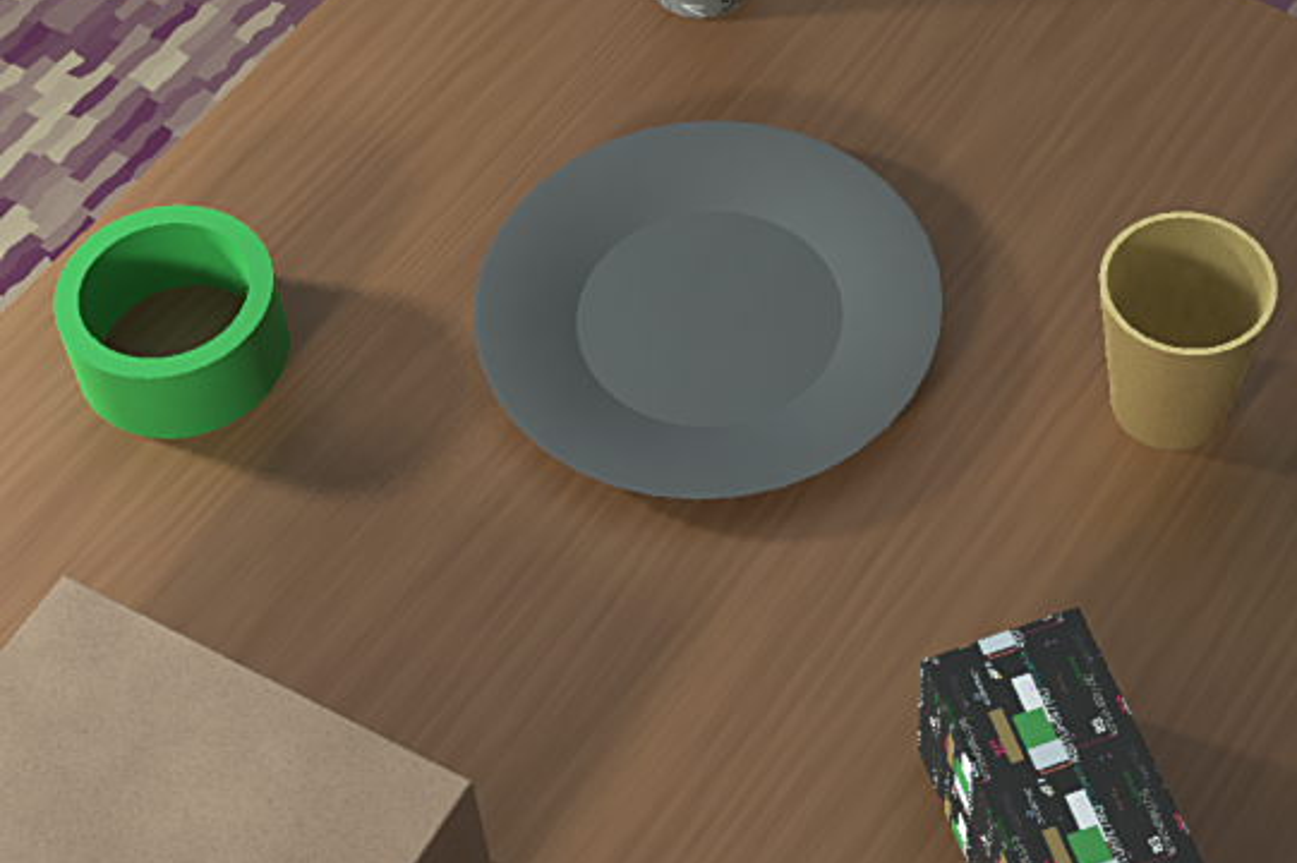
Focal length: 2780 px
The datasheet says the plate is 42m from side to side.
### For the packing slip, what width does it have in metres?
42m can't be right. It looks like about 0.22m.

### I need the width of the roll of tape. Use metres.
Looks like 0.09m.

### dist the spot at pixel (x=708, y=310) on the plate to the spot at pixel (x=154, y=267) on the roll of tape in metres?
Estimated: 0.26m.

